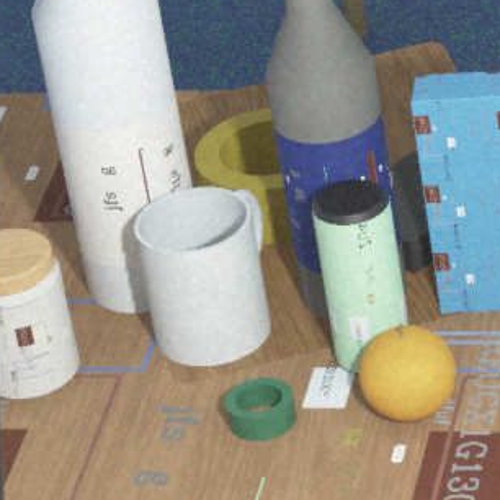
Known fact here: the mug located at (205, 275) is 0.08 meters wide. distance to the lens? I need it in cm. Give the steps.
Physical span ≈ 8.0 cm, as given
Edges: (145, 288), (261, 265)
Span in pixels = √((261 - 145)² + (288 - 265)²) = 118 px
Focal length ≈ 3610 px
Depth = focal length · physical span / span in pixels = 3610 · 8.0 / 118 = 244.7 cm
